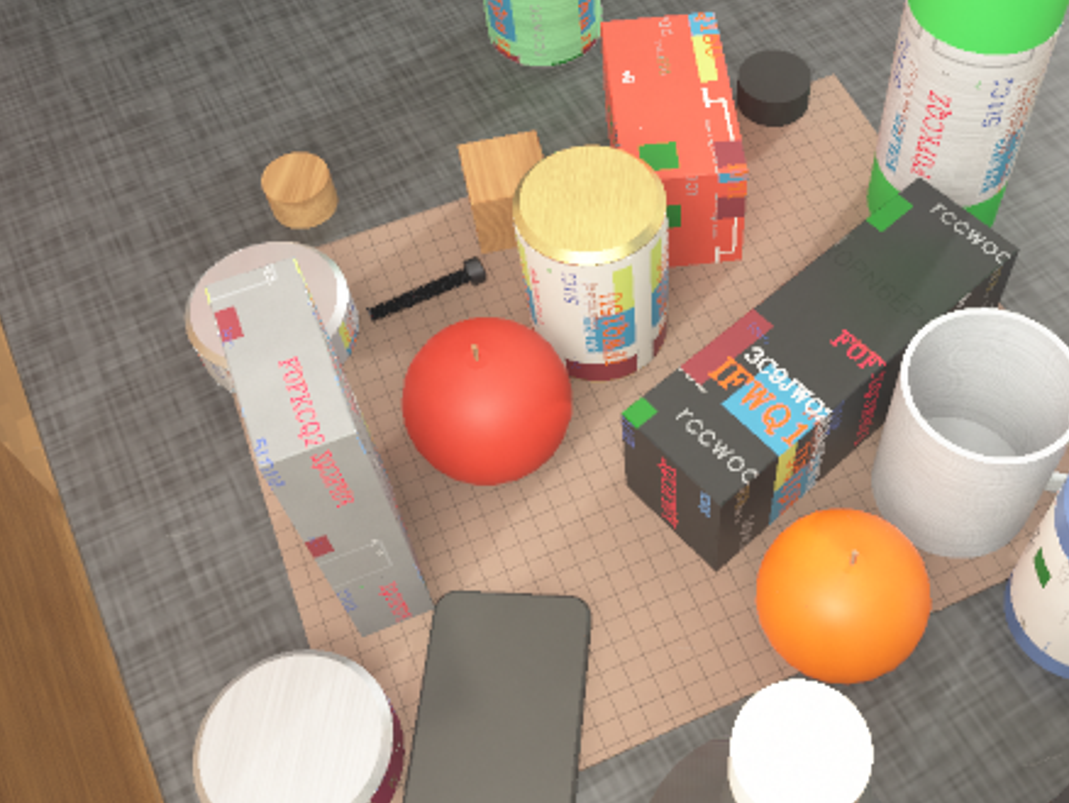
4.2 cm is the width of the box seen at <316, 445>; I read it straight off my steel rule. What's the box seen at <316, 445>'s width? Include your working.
True size ≈ 4.2 cm, as given
Answer: 4.2 cm
